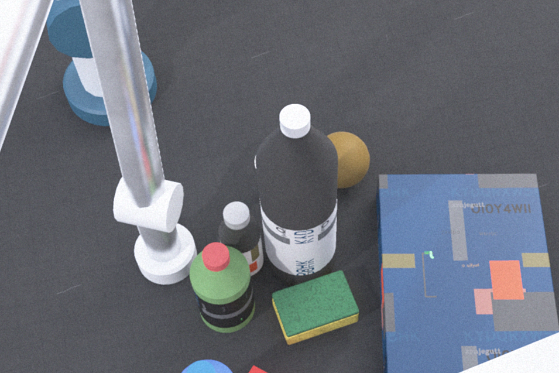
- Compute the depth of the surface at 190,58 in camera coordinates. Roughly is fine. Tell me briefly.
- The surface at 190,58 sits about 132 cm away.
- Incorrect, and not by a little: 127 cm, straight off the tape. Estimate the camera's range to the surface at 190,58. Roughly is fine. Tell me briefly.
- The stated value is 127 cm.
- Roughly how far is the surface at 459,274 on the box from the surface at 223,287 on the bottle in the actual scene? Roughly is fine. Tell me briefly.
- It comes to 27 cm.
